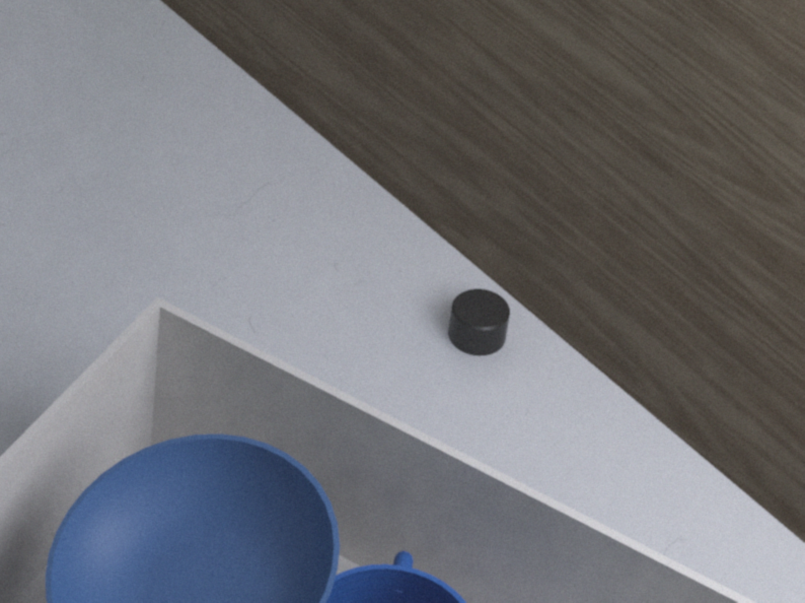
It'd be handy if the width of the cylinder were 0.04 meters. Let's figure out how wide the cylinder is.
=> 0.03 meters
